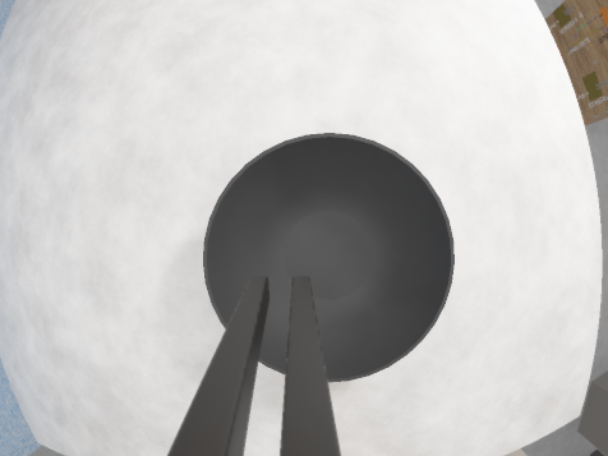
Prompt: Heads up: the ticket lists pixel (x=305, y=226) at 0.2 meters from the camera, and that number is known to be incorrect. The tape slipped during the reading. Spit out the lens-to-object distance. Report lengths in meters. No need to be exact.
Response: Approximately 0.25 meters.

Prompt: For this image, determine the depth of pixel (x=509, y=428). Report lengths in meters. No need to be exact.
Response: Approximately 0.25 meters.

